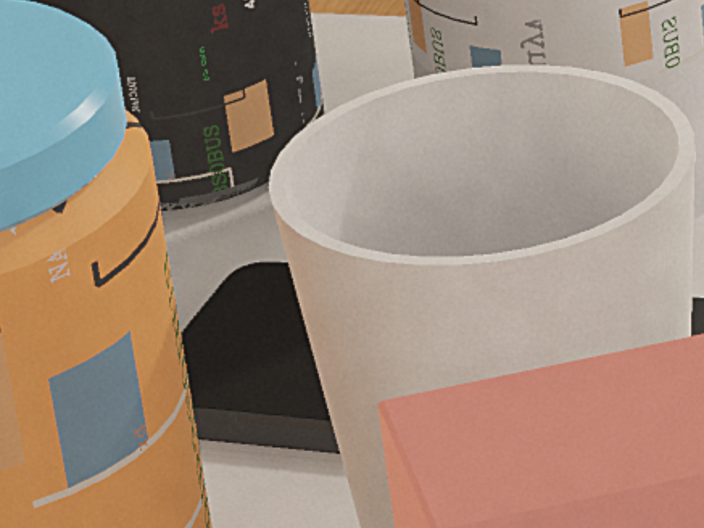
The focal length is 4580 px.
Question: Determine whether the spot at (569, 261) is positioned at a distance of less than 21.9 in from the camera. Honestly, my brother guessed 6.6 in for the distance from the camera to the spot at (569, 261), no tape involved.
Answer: no

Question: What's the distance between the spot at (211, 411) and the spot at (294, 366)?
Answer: I'd say 0.9 in.

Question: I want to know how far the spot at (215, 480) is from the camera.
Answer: That's 38.9 in.

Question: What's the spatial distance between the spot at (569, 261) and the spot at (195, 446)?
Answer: I'd say 3.5 in.

